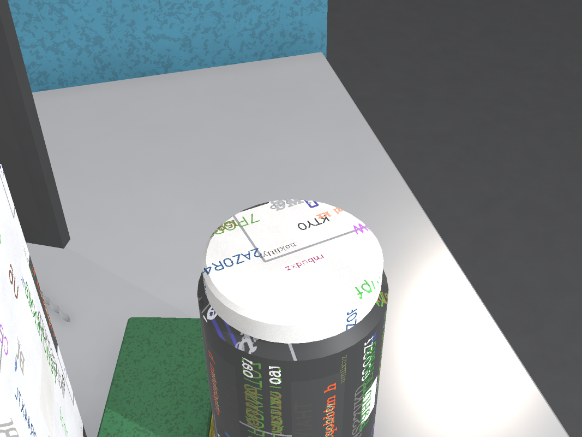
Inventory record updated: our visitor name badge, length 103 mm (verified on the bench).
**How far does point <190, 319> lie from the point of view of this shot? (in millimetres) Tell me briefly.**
481 mm or so.

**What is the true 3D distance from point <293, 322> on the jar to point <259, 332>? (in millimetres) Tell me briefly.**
Looks like 16 mm.

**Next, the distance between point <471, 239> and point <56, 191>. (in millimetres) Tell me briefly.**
Looks like 1633 mm.

